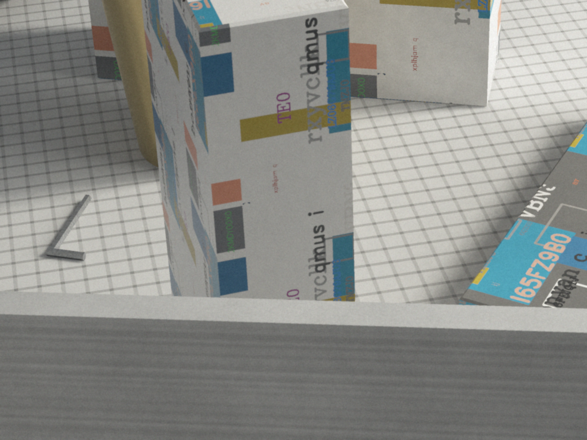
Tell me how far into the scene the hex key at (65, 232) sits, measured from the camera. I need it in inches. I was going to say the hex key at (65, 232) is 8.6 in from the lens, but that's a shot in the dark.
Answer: The camera is 25.9 in from the hex key at (65, 232).
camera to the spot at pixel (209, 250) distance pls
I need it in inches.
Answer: The camera is 18.3 in from the spot at pixel (209, 250).
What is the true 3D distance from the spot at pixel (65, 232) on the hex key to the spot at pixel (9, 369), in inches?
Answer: That's roughly 9 in.
